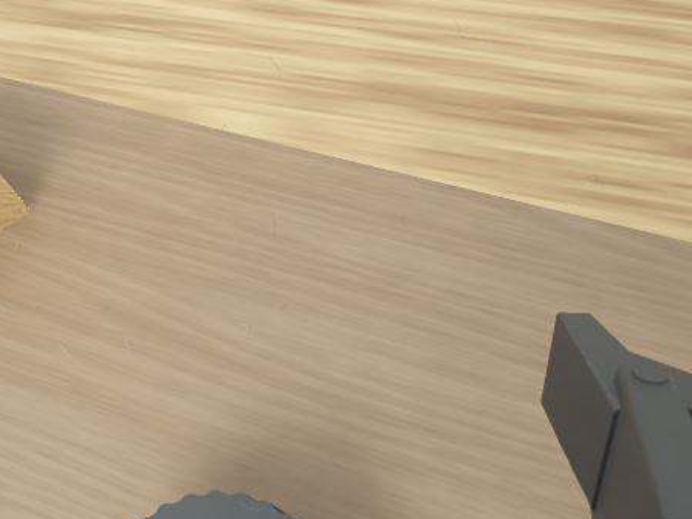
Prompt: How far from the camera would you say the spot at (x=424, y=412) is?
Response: 18.6 centimetres

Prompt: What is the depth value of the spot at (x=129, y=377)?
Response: 19.7 centimetres

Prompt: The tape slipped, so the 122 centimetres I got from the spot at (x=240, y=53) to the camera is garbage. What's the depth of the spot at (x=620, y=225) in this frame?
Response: 21 centimetres

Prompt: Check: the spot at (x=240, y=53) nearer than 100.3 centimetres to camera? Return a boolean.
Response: True

